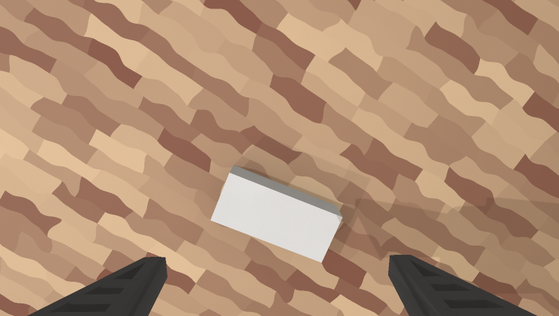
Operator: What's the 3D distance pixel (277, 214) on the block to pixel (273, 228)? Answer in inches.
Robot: approximately 0.3 inches
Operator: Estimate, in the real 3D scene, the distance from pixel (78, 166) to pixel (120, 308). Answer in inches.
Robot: approximately 7 inches
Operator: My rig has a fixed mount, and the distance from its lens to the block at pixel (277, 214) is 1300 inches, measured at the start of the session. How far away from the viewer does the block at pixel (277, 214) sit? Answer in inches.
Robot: It looks closer to 8.3 inches, so I'd double-check that 1300 inches.
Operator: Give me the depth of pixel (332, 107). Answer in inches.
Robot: approximately 8.8 inches
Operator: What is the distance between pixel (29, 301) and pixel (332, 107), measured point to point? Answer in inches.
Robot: approximately 9.3 inches
